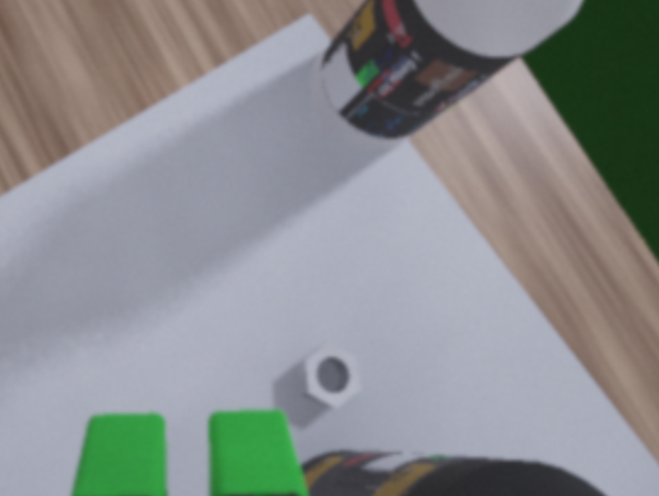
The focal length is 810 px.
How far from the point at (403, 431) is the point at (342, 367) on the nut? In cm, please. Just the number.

3.3

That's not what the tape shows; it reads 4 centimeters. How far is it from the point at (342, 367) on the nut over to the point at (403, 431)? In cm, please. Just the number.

4

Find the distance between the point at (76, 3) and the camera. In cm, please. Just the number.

37.1

